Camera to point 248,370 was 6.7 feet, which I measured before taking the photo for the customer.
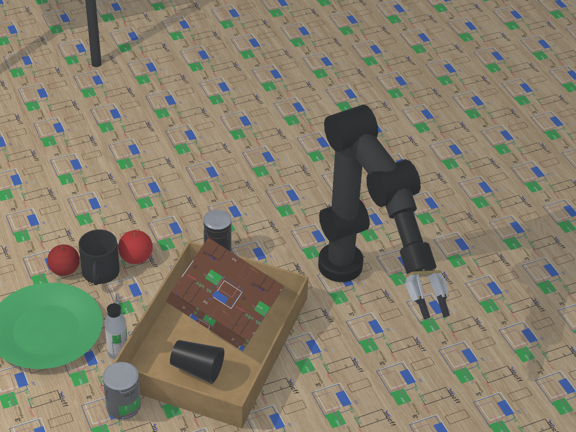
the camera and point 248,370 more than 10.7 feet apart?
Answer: Nope
